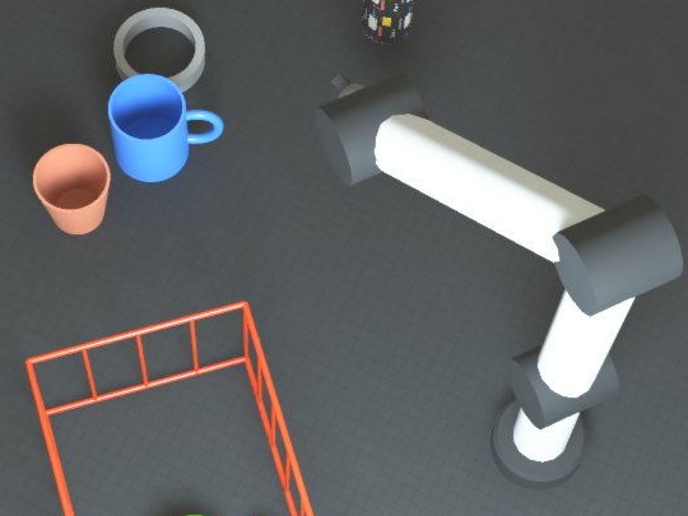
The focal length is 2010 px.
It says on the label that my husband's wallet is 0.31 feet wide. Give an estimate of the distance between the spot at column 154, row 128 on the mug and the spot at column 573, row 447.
1.8 feet
